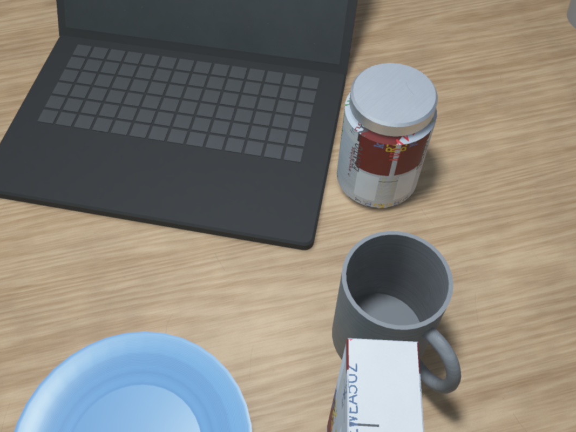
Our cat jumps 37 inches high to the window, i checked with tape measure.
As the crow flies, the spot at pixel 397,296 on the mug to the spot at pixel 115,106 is 13.1 inches.
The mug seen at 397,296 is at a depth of 21.1 inches.
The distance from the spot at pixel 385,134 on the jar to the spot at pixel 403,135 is 0.6 inches.
